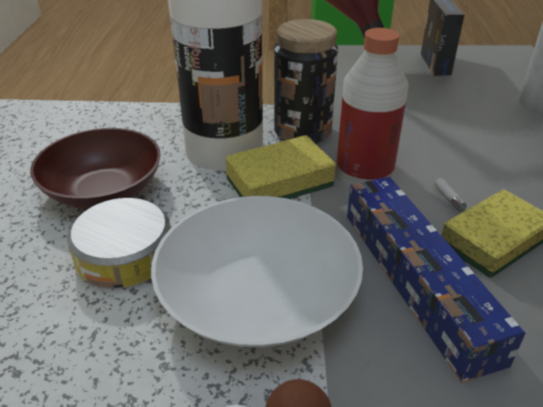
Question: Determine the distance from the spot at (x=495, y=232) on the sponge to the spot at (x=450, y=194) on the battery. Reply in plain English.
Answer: Around 0.079 m, point to point.

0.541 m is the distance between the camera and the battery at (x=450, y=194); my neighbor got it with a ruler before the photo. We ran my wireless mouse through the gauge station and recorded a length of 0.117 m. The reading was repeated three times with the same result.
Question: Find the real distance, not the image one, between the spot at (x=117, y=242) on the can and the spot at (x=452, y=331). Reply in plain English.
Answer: It comes to 0.266 m.

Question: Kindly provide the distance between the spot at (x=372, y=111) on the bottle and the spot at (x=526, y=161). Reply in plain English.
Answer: It comes to 0.216 m.

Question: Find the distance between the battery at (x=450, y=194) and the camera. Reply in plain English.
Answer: 0.541 m.

